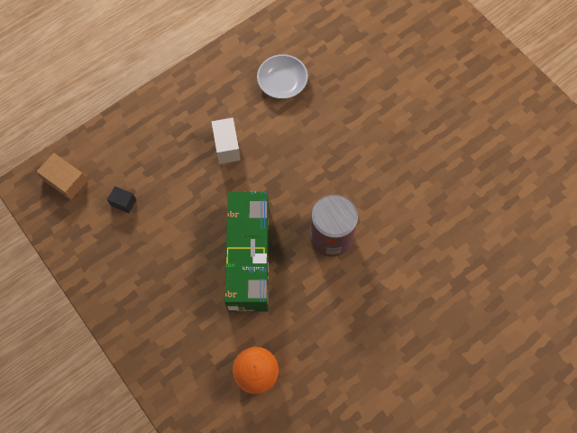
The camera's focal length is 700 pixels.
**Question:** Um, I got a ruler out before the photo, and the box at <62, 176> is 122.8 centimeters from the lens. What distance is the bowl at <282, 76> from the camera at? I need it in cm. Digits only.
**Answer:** 133.6

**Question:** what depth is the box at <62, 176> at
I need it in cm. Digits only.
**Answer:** 122.8

